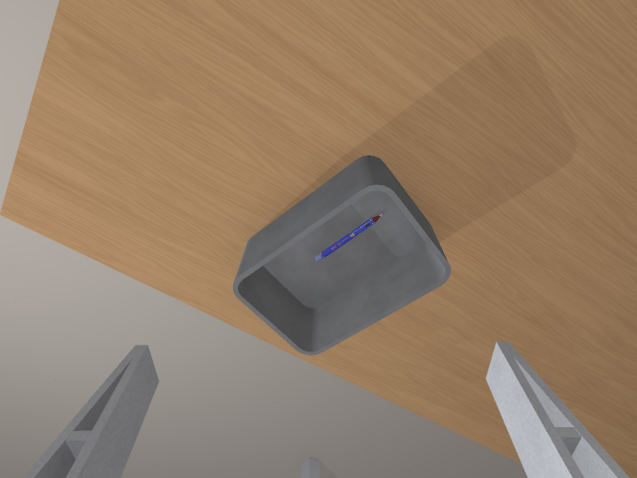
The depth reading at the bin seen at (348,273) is 47.3 centimeters.
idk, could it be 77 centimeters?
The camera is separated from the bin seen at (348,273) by 47.3 centimeters.
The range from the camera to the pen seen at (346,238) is 44.1 centimeters.
